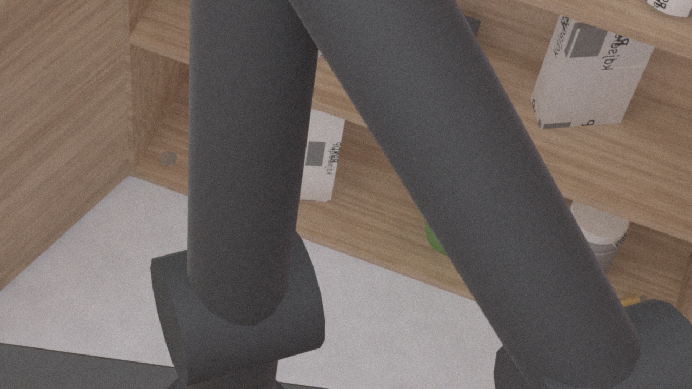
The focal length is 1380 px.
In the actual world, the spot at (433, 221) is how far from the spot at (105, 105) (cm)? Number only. 116.3
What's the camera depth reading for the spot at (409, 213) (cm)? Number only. 172.1
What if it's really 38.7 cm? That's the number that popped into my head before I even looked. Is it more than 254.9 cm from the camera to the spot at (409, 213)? No
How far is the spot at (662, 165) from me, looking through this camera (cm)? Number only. 148
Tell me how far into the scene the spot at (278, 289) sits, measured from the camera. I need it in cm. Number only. 55.6
